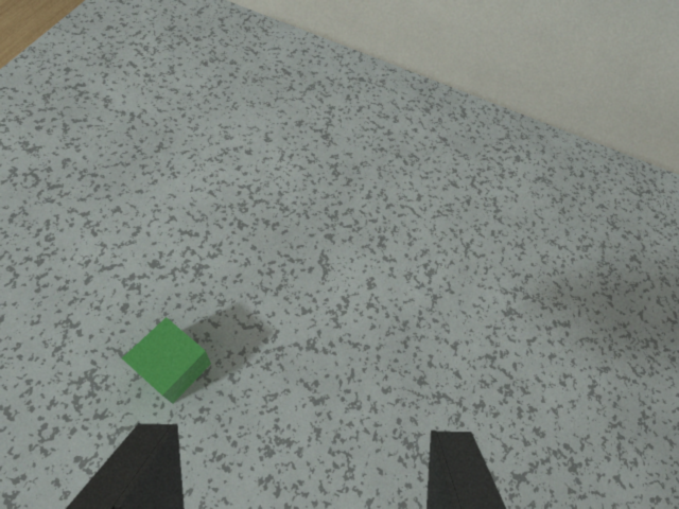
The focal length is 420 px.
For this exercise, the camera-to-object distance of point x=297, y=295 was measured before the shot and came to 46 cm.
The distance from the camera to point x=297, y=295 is 46 cm.
